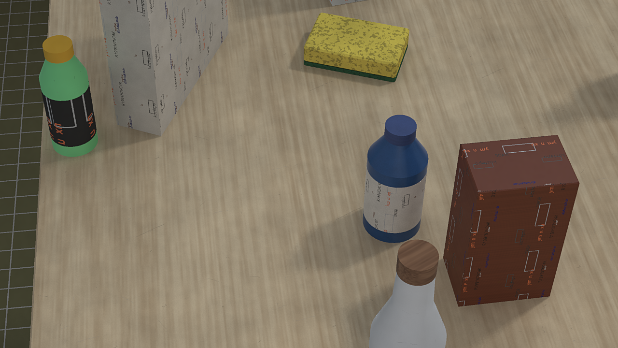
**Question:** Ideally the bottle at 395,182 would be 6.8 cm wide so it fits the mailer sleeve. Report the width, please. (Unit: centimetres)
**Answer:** 5.8 cm

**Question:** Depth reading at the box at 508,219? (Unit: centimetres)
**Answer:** 98.3 cm

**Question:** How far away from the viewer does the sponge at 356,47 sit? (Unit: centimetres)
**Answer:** 130.1 cm

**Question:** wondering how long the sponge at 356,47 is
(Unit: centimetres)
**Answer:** 11.6 cm

